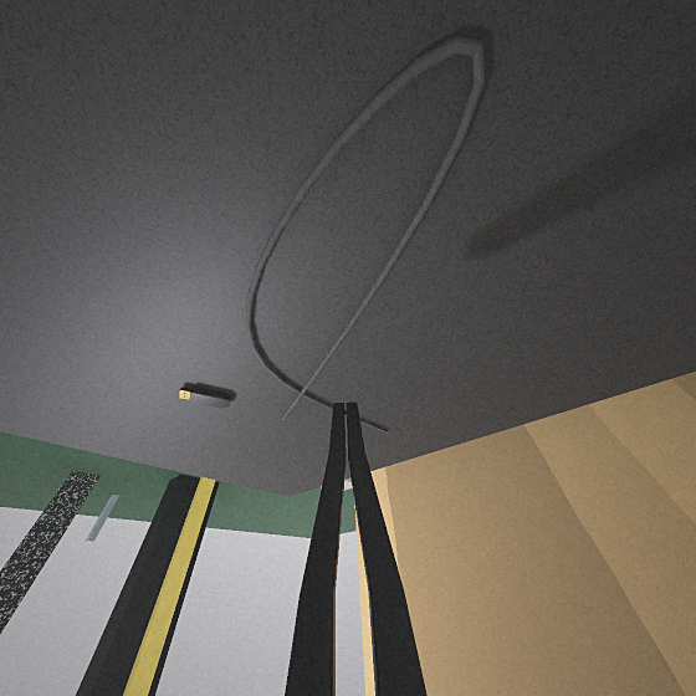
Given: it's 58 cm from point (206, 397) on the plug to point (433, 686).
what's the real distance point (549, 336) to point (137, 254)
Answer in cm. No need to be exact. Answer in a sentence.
The 3D distance between point (549, 336) and point (137, 254) comes to 28 cm.
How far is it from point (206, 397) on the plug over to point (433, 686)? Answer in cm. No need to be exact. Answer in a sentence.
The direct distance between point (206, 397) on the plug and point (433, 686) works out to 58 cm.
